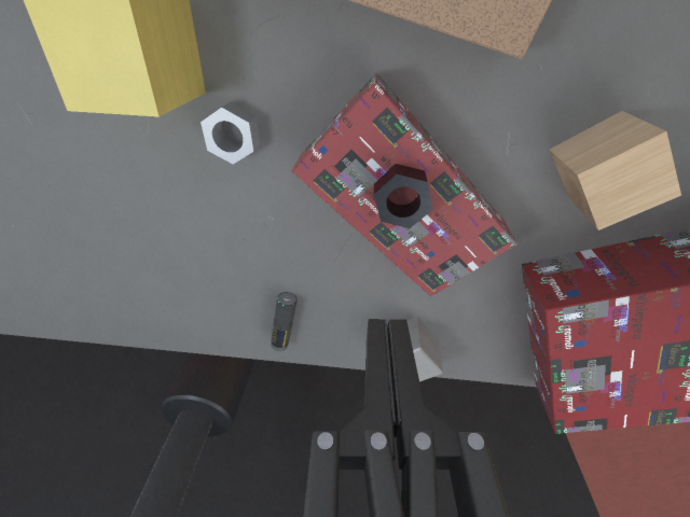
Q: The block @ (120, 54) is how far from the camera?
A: 6.8 inches
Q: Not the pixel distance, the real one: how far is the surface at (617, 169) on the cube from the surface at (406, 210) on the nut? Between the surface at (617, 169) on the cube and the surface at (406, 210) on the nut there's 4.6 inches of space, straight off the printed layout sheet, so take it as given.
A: 4.6 inches
